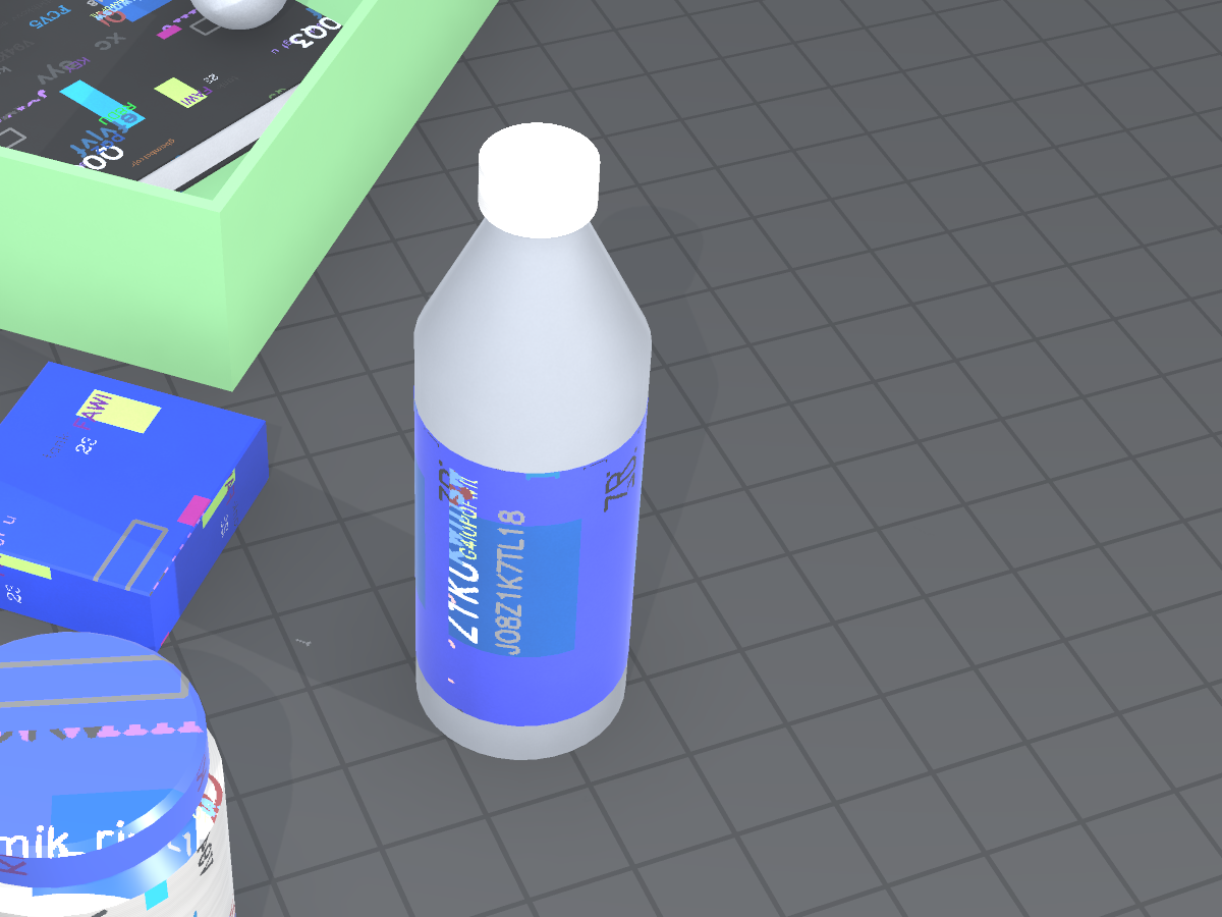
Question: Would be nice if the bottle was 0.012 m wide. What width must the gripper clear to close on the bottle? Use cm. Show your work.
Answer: Depth ≈ 69.0 cm
Opposite edges: (414, 441), (644, 441)
Apparent span = 644 − 414 = 230 px
Focal length ≈ 2600 px
Real span = depth × apparent span / focal length = 69.0 × 230 / 2600 = 6.1 cm
